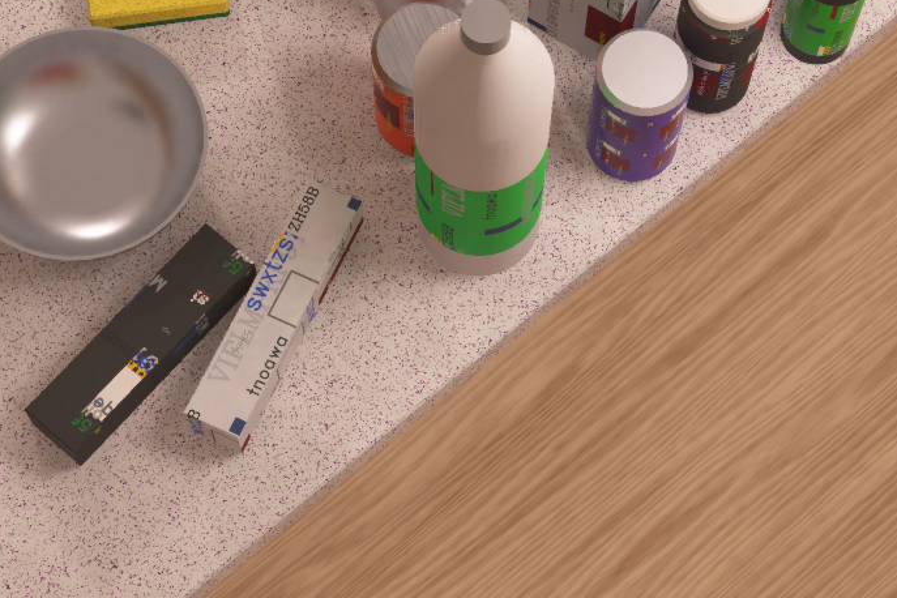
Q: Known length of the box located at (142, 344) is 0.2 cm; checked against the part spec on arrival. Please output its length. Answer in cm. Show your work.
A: 0.2 cm can't be right, so I'll go by the picture.
Depth ≈ 156.5 cm
Endpoints: (51, 439), (234, 247)
Span in the image = √((234 - 51)² + (439 - 247)²) = 265 px
Focal length ≈ 2300 px
True span = depth · span in the image / focal length = 156.5 · 265 / 2300 = 18.0 cm
